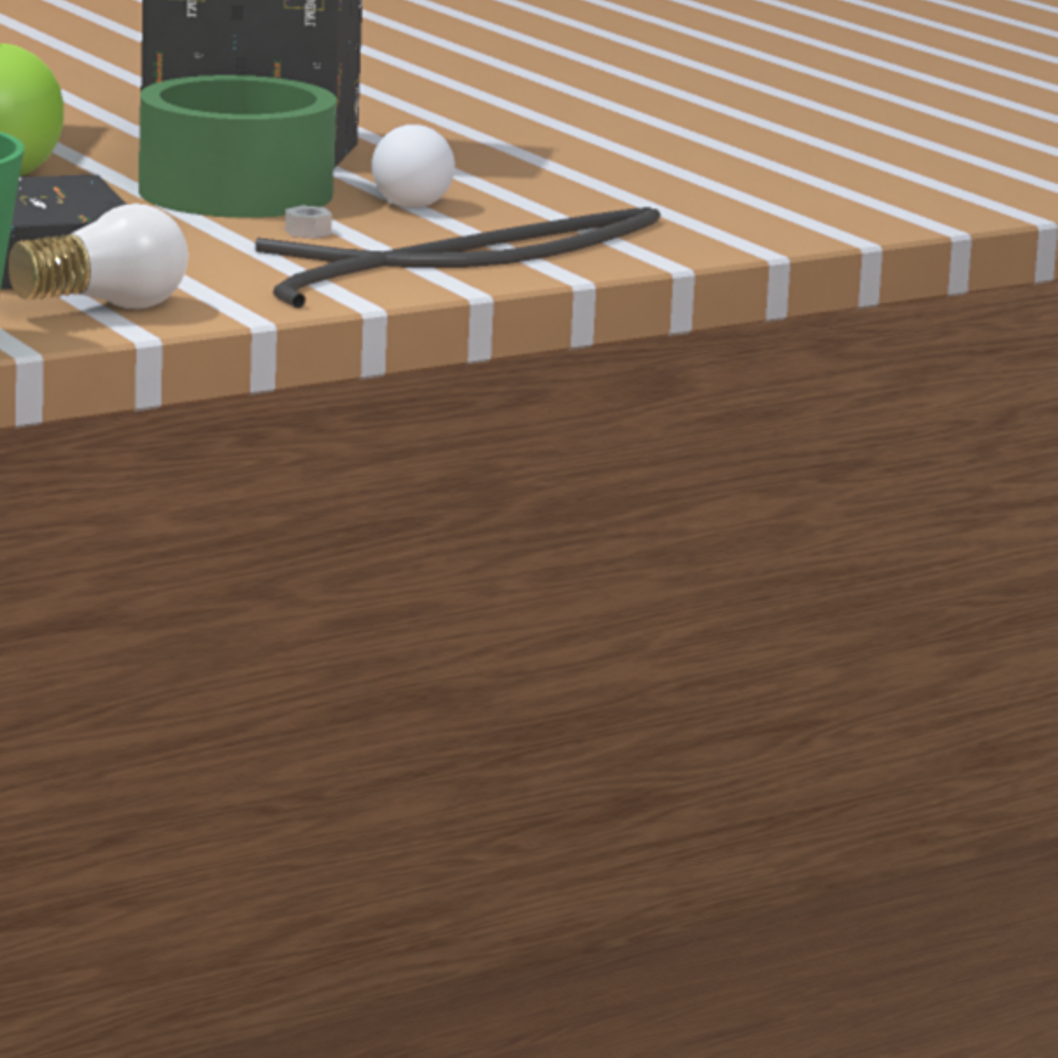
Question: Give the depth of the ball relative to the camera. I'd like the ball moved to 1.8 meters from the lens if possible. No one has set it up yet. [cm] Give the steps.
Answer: Real span ≈ 3.9 cm
Edges: (384, 137), (442, 195)
Span in pixels = √((442 - 384)² + (195 - 137)²) = 82 px
Focal length ≈ 3370 px
Distance from the camera = focal length × real span / span in pixels = 3370 × 3.9 / 82 = 160.3 cm
